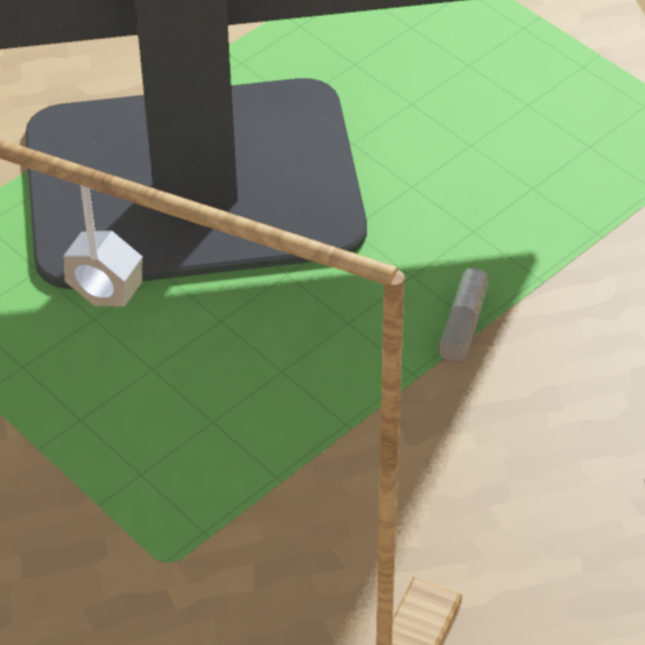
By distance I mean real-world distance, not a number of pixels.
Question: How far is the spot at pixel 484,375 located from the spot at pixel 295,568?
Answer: Straight line: 18.4 centimetres.

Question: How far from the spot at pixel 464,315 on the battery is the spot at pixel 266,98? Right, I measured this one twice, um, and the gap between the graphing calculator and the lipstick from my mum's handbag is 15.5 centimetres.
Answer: Looks like 24.4 centimetres.

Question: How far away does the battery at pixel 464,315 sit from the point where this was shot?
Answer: 128.3 centimetres, roughly.

